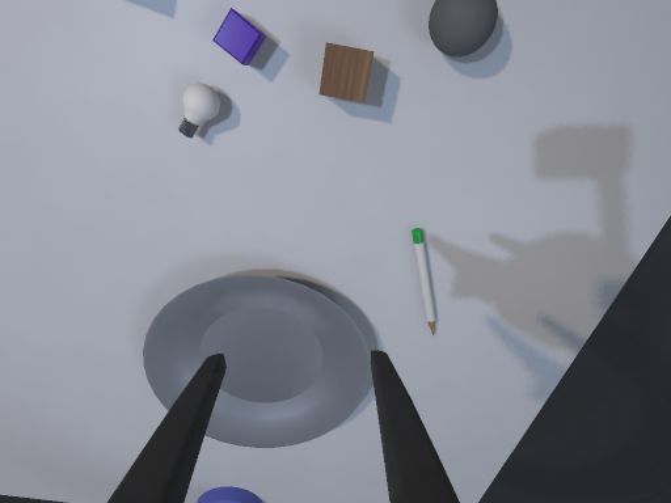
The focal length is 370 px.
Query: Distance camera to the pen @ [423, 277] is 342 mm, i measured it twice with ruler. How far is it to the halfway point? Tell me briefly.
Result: It works out to 171 mm.
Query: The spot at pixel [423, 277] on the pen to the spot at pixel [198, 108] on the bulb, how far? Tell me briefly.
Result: Straight line: 231 mm.
